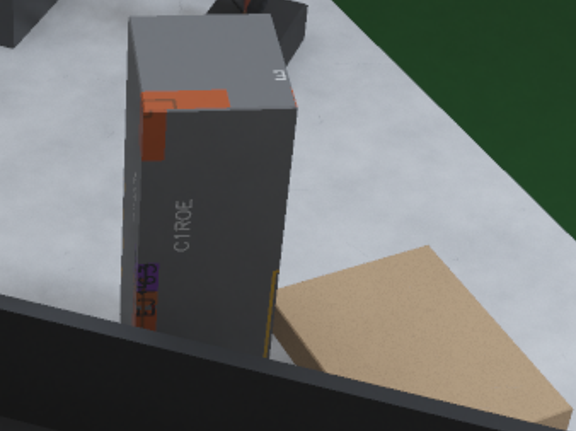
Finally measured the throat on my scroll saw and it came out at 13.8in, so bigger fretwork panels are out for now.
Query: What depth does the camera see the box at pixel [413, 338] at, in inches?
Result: Roughly 31.3in from the viewpoint.
